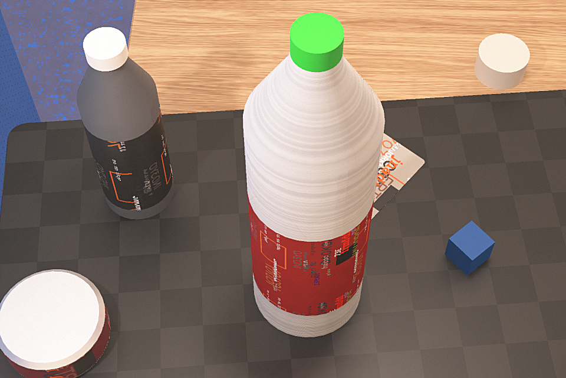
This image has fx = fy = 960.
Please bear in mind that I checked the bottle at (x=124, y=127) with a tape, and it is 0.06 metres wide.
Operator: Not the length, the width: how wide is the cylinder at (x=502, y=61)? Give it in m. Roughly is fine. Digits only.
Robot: 0.05
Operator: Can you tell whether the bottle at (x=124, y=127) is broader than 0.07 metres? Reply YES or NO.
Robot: NO
